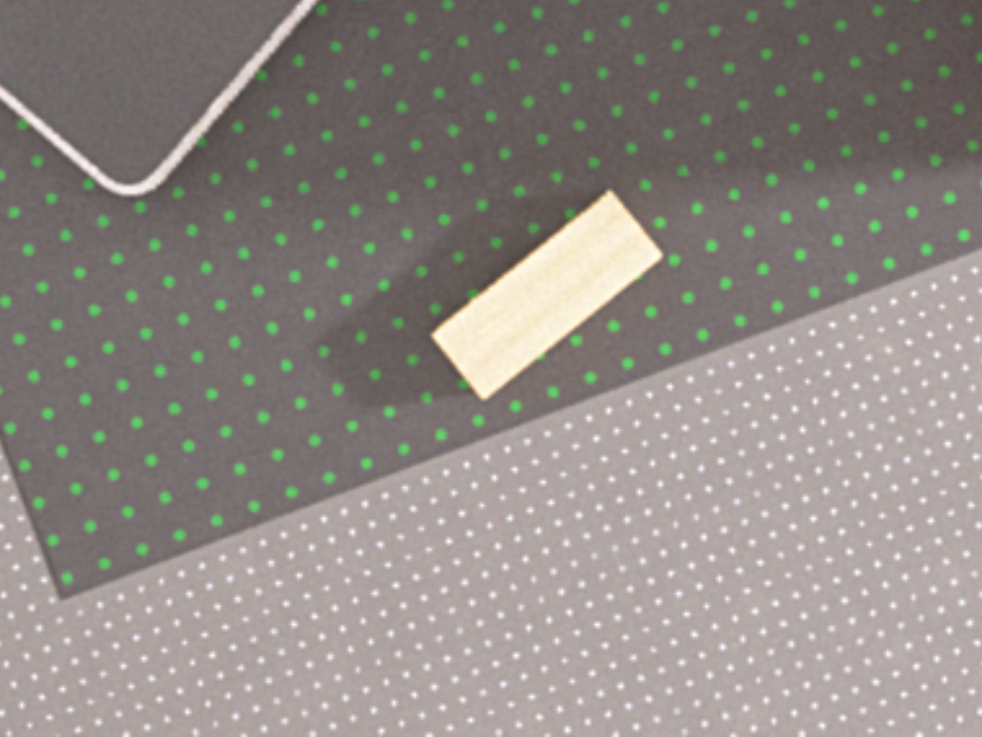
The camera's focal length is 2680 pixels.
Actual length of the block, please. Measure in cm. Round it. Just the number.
6
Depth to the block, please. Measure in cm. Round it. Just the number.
66
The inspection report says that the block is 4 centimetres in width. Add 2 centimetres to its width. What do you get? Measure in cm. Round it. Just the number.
6
